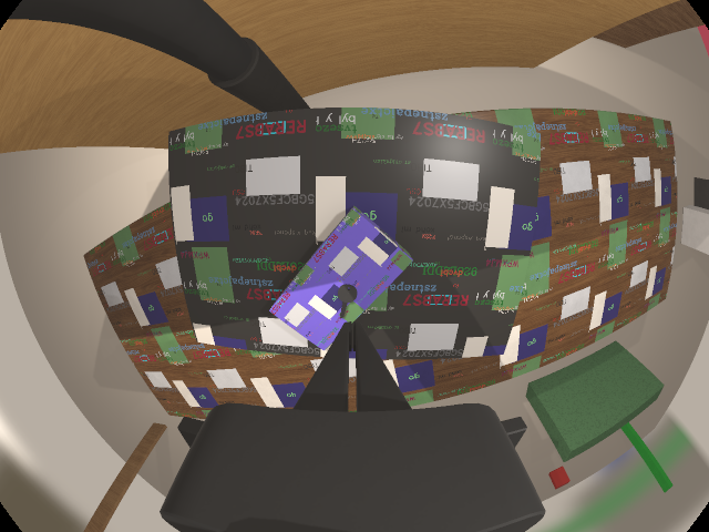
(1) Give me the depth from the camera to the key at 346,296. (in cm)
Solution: The depth is 36.4 centimetres.
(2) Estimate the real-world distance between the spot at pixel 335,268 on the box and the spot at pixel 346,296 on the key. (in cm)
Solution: Roughly 4.2 centimetres in a straight line.
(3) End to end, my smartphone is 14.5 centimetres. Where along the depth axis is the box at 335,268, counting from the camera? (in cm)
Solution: It's 35.5 centimetres away.
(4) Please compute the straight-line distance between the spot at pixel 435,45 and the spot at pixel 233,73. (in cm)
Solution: I get 65.1 centimetres.
